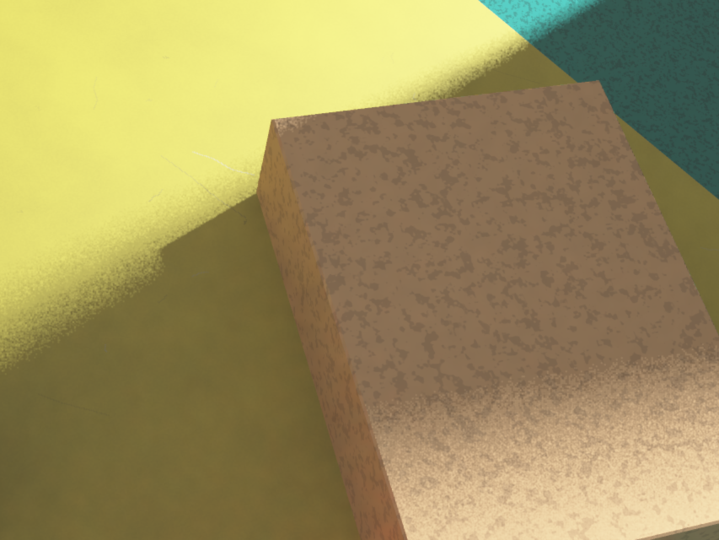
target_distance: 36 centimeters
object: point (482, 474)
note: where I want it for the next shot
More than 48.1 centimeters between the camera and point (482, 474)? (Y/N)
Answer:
N
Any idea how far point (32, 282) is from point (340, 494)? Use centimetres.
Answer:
13 centimeters
